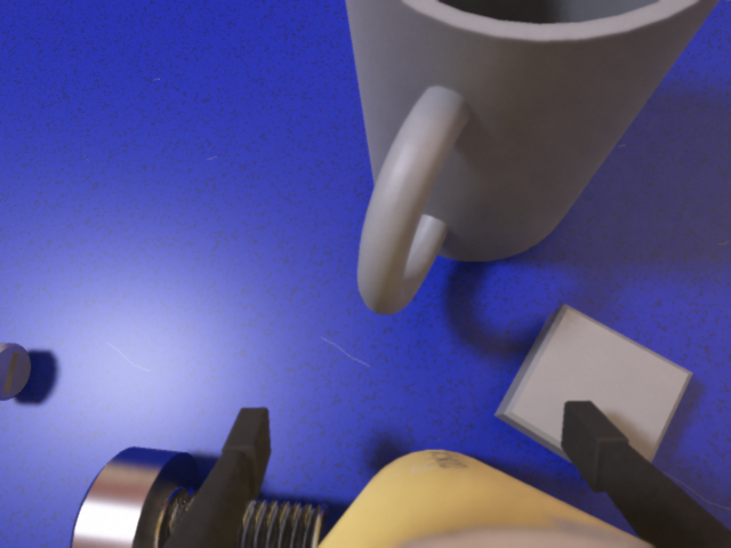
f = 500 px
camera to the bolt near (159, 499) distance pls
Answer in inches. 5.2 in
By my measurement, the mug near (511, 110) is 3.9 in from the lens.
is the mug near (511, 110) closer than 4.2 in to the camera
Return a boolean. true
